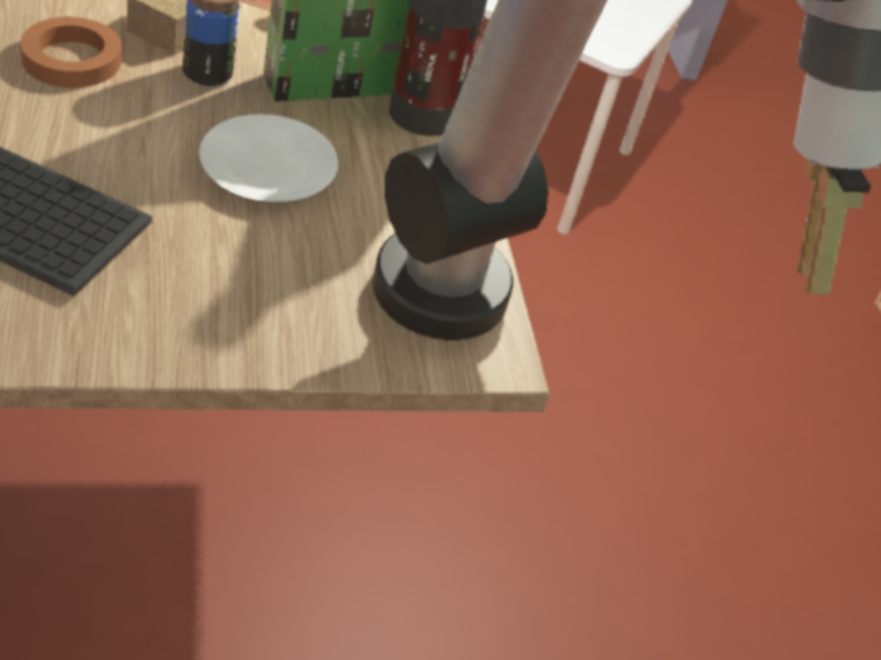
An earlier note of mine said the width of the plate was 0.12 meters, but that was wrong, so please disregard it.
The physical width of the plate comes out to 0.15 meters.
